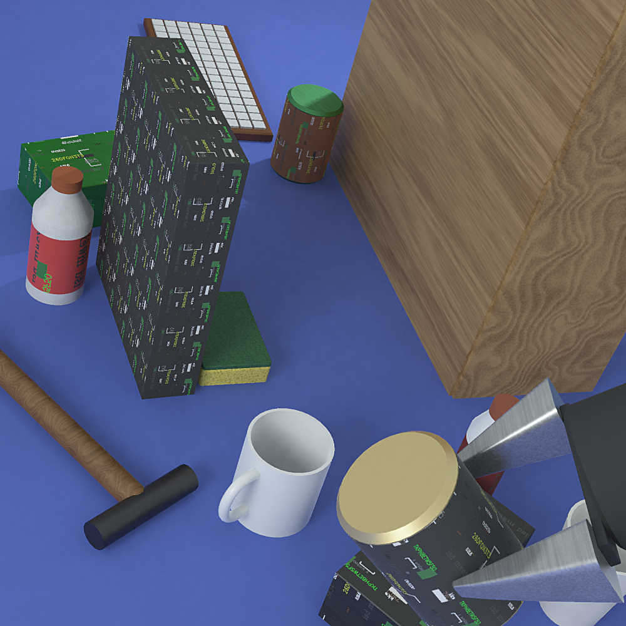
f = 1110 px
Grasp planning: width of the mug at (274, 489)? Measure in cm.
7.6

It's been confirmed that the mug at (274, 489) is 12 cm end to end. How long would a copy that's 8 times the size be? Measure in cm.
96

